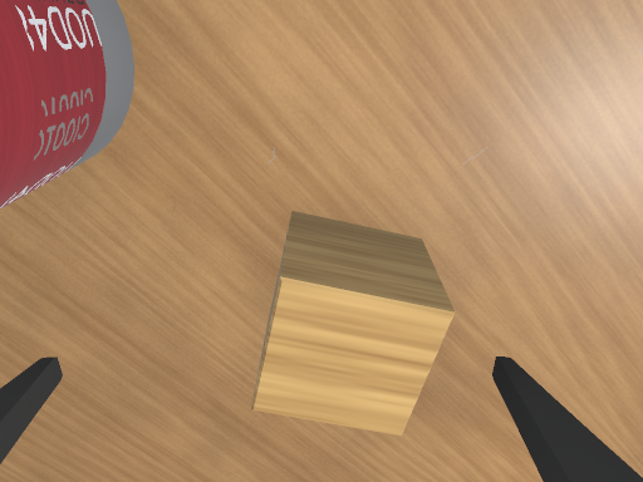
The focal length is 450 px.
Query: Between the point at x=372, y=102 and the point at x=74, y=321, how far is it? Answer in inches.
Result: about 4.2in
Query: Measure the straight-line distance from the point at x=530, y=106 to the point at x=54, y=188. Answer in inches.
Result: about 4.7in
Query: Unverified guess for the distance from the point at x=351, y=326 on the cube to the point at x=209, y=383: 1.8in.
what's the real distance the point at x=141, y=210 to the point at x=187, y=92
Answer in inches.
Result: about 1.3in
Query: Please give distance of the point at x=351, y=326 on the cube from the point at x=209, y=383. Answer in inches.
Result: about 2.9in
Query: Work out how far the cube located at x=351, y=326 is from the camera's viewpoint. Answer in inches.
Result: about 3.6in
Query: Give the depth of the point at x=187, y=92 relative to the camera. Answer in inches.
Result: about 4.1in
